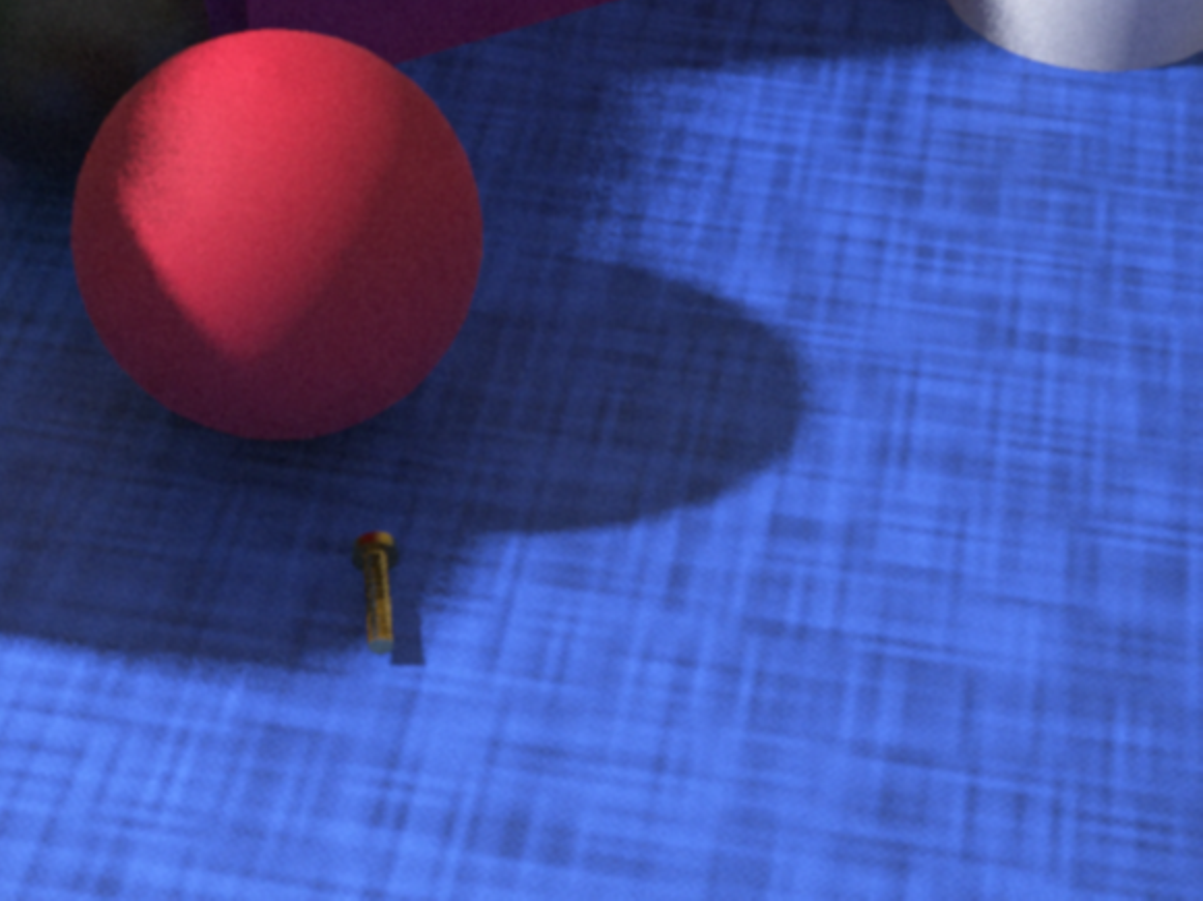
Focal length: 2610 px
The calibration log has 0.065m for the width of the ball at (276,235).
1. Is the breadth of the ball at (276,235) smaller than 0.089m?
Yes.
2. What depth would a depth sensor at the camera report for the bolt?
The depth is 0.414m.
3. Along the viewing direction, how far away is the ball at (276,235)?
Depth: 0.396m.
